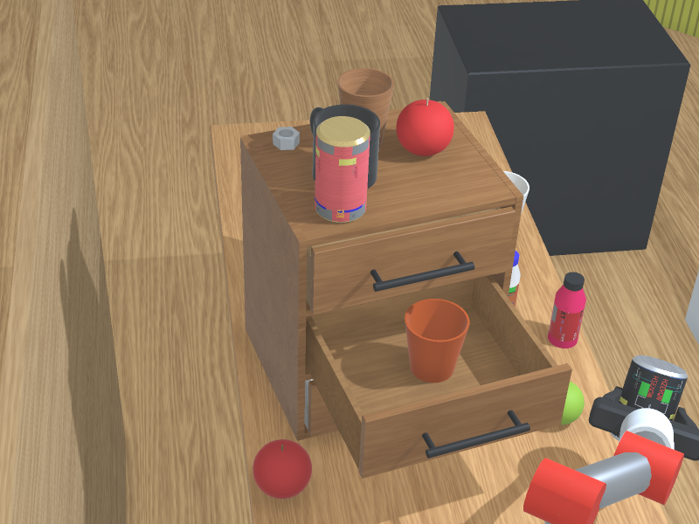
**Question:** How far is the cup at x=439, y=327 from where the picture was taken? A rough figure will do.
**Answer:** The depth is 164 cm.

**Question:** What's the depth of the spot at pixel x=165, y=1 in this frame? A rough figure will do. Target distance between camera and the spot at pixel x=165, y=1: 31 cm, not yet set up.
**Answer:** About 466 cm from the camera.

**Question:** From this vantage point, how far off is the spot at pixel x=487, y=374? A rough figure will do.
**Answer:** Estimated at 164 cm.

